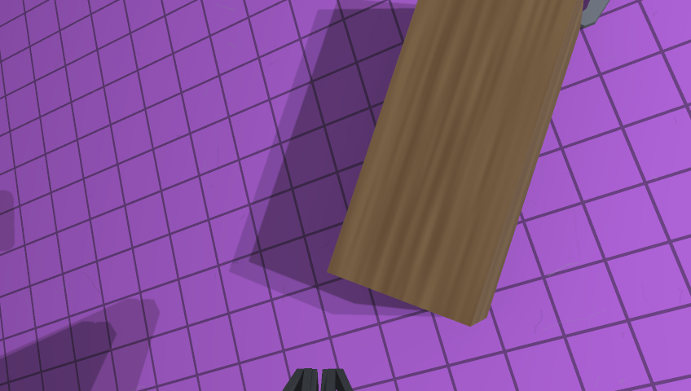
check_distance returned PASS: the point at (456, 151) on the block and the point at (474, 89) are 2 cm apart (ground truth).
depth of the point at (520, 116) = 16.6 cm
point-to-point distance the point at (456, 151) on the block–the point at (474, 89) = 2 cm
